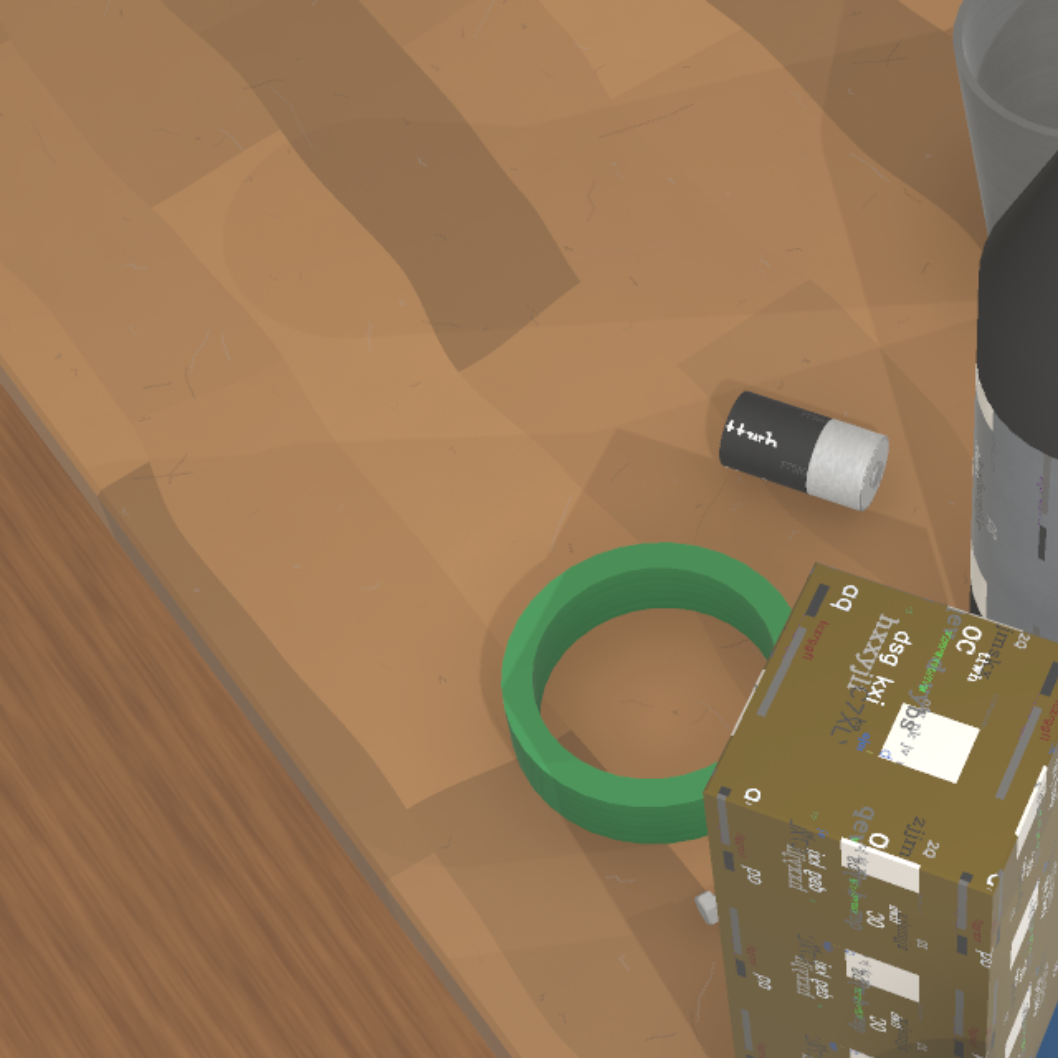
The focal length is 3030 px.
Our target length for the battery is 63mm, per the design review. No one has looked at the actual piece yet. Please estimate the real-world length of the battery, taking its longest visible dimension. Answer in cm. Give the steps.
Distance ~ 98.6 cm
Opposite edges: (726, 424), (882, 476)
Apparent size = sqrt((882 - 726)**2 + (476 - 424)**2) = 164 px
True size = distance * apparent size / focal length = 98.6 * 164 / 3030 = 5.3 cm
